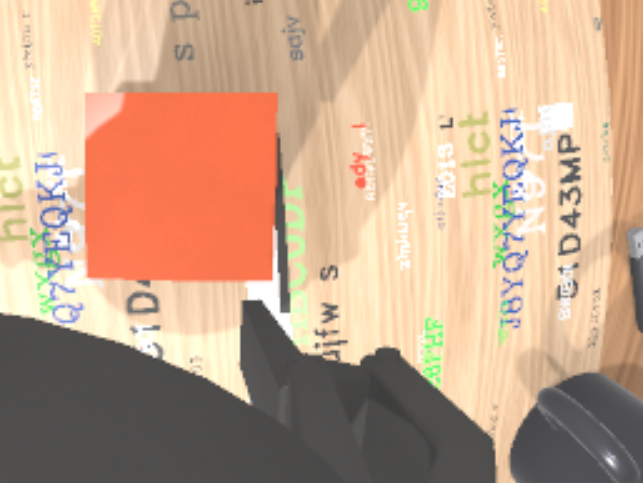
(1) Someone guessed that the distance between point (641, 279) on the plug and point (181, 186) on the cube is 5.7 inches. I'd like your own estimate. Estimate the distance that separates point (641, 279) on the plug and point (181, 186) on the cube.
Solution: ~8.8 inches
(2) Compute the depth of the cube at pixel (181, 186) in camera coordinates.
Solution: ~6.3 inches
